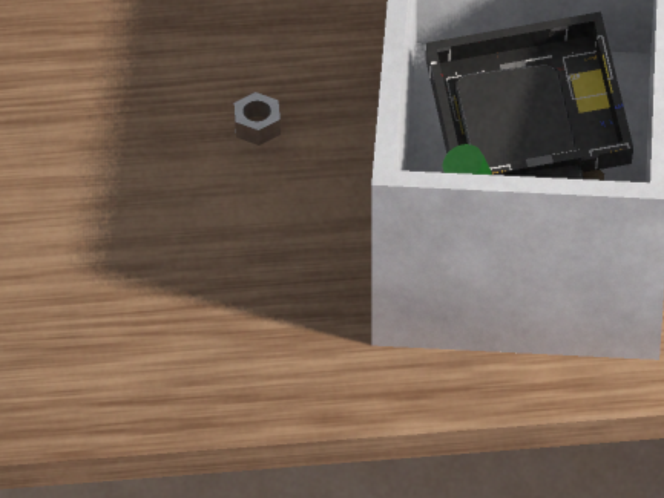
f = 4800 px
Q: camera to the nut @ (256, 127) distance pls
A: Roughly 3.5 m.
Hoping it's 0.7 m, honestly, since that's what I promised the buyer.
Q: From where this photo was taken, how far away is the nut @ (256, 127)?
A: Roughly 3.5 m.
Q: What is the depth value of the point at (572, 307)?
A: Roughly 3.3 m.
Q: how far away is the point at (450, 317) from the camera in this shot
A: Roughly 3.3 m.
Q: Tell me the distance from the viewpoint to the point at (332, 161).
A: Roughly 3.5 m.
